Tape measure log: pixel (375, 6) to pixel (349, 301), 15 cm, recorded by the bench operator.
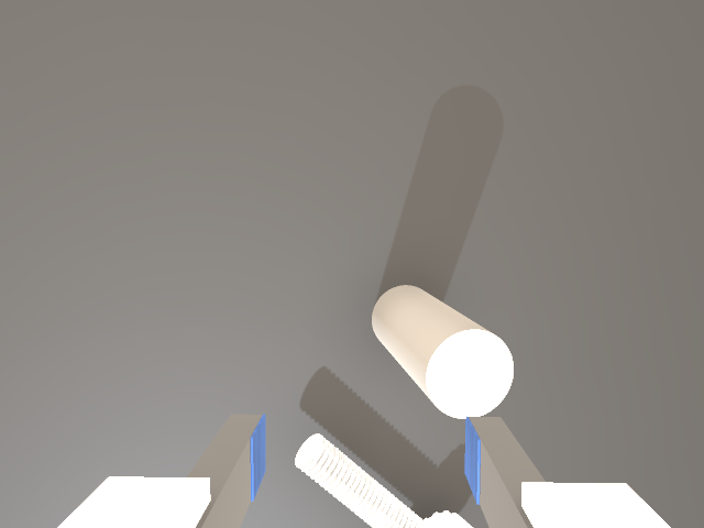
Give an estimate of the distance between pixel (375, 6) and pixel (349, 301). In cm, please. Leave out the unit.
15
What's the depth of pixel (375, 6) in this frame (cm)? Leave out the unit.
27.3
